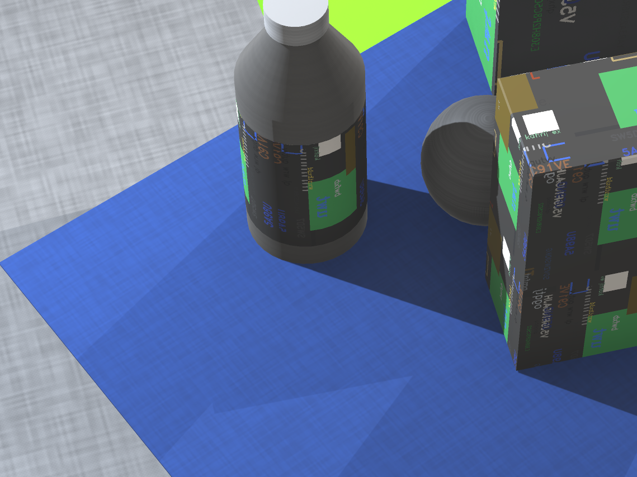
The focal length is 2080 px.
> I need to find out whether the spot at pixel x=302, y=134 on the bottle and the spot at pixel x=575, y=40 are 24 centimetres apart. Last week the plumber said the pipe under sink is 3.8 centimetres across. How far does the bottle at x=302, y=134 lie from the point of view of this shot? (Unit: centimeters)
97.9
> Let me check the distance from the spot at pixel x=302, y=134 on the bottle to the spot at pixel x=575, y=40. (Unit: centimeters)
19.4
